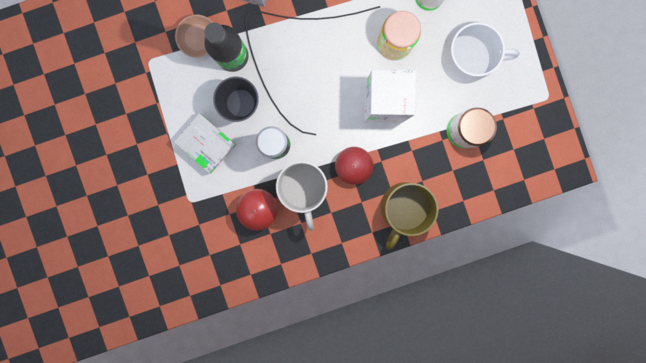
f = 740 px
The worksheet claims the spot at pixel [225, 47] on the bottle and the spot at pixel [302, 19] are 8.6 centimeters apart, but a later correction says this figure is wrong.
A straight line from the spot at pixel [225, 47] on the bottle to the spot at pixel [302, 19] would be 22.4 centimeters long.
